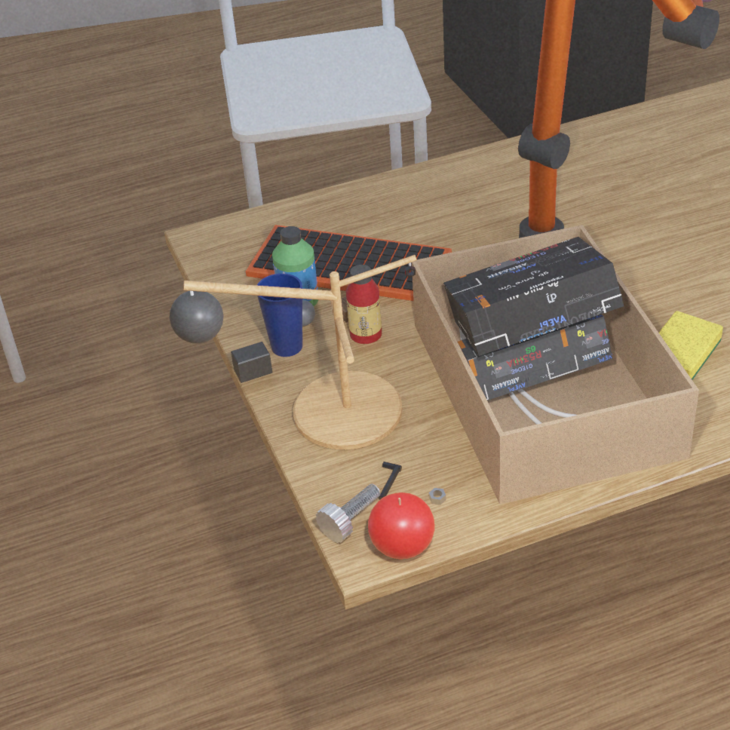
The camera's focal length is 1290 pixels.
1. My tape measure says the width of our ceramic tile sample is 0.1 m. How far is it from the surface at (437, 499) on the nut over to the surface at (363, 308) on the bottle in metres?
About 0.3 m.
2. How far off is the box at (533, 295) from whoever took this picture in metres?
About 1.6 m.
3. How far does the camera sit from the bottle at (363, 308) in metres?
About 1.9 m.
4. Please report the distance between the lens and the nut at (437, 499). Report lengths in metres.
About 1.6 m.
